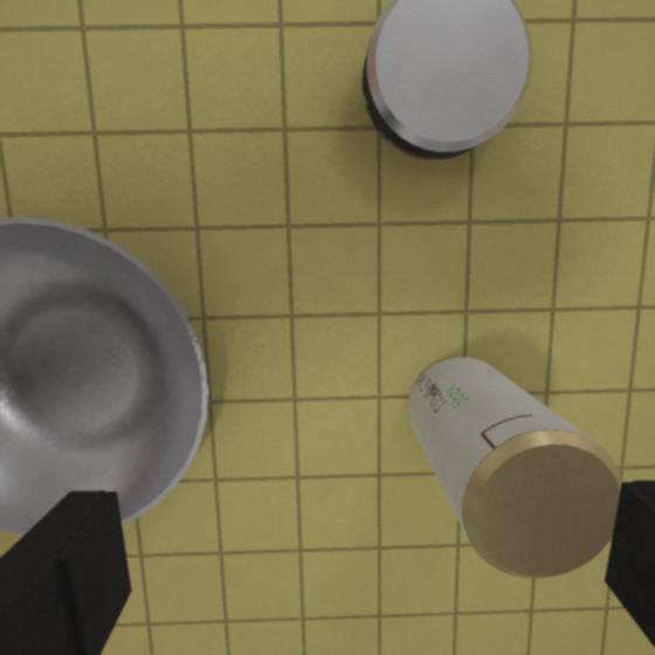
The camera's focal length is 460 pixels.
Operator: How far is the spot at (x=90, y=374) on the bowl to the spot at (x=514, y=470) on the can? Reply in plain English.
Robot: Between the spot at (x=90, y=374) on the bowl and the spot at (x=514, y=470) on the can, the distance is 249 millimetres.
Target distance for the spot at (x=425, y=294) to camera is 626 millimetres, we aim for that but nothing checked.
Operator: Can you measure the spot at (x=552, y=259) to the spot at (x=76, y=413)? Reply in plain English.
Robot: The 3D distance between the spot at (x=552, y=259) and the spot at (x=76, y=413) comes to 316 millimetres.
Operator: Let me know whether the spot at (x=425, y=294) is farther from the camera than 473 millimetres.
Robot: no
